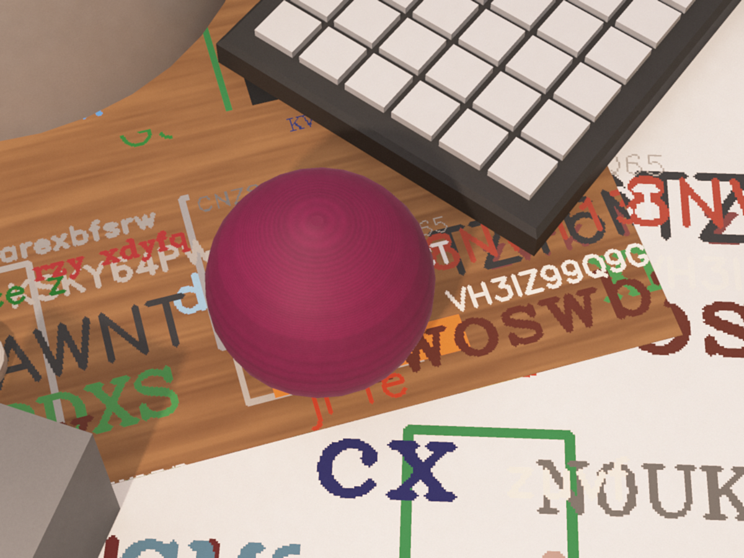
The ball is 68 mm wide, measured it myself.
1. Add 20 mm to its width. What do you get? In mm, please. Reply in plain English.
That comes to 88 mm.
